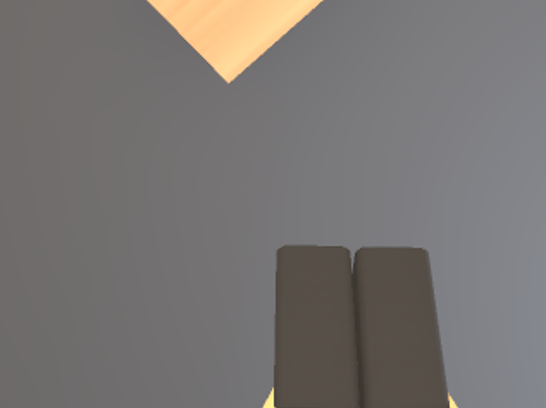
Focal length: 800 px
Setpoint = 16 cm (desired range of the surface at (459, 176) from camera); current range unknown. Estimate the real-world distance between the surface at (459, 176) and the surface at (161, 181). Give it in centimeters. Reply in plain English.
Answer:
Approximately 8.6 cm.
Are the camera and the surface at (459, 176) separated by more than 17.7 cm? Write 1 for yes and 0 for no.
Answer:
1
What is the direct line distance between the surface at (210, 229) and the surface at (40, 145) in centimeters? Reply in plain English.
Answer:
It's about 5.4 cm.
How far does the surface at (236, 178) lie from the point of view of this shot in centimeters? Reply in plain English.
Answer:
Estimated at 22.7 cm.
